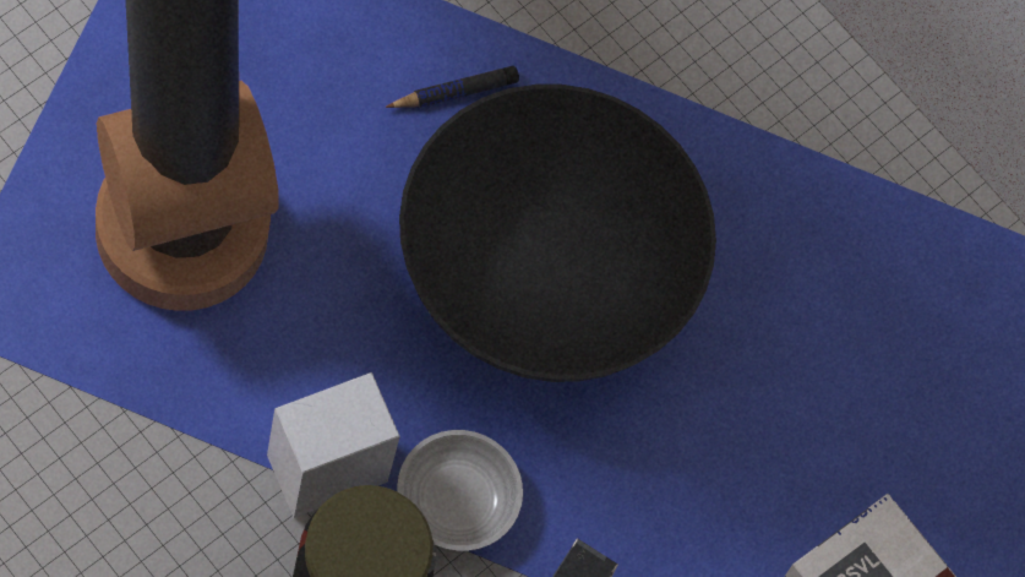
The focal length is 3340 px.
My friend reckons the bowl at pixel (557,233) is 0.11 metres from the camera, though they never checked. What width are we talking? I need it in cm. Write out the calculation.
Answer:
Depth ≈ 206.8 cm
Opposite edges: (401, 233), (714, 233)
Size in pixels = 714 − 401 = 313 px
True size = depth × size in pixels / focal length = 206.8 × 313 / 3340 = 19.4 cm
